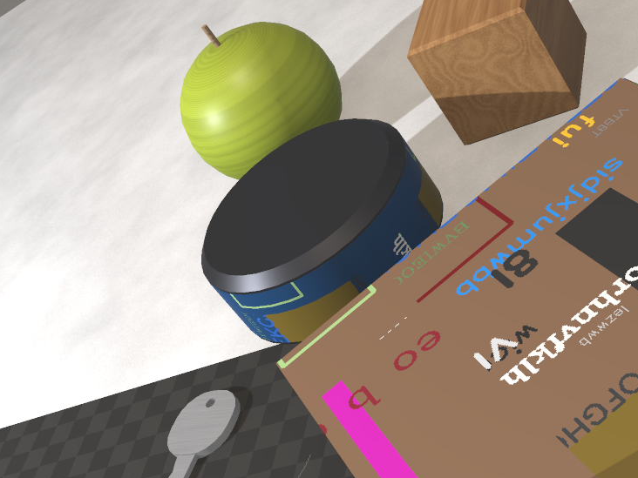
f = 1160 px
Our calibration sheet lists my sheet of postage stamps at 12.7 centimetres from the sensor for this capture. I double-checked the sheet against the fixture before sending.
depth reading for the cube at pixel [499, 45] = 40 centimetres
